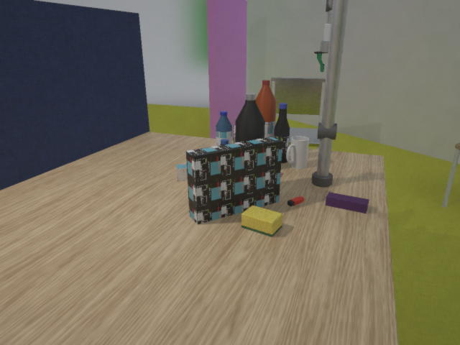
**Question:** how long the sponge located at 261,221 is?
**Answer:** 10.3 centimeters

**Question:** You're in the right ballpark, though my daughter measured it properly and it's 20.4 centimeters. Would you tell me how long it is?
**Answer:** 20.4 centimeters

